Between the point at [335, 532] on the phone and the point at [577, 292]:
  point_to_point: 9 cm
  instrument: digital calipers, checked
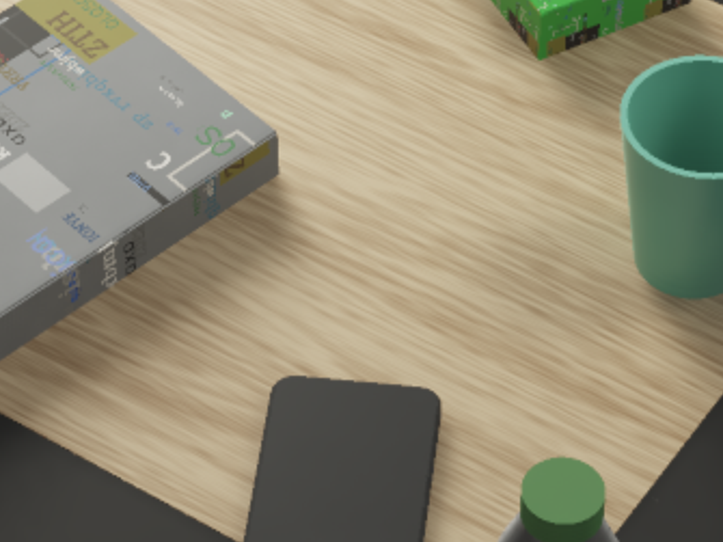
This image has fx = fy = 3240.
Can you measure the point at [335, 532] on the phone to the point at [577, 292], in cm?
9

